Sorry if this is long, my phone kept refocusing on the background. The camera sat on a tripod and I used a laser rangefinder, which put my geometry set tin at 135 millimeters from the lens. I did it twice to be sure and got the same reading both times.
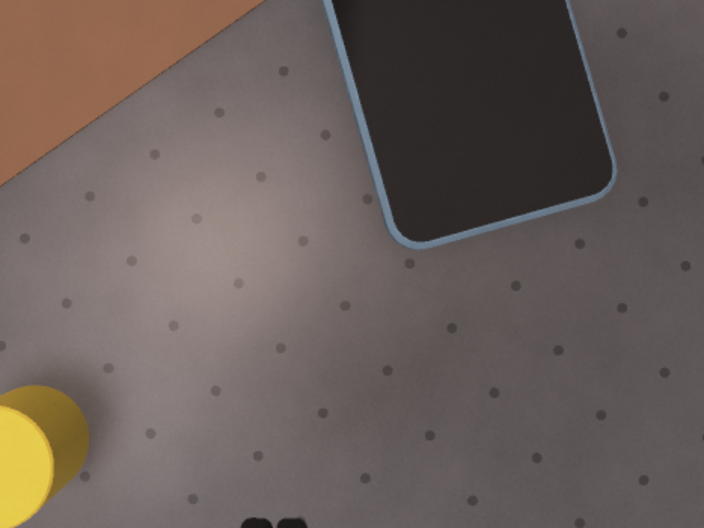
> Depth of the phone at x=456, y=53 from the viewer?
That's 177 millimeters.
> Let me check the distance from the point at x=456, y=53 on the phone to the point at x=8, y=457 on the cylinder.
Approximately 165 millimeters.
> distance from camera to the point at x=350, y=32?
The point at x=350, y=32 sits about 175 millimeters away.
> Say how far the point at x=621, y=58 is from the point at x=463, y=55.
Estimated: 52 millimeters.
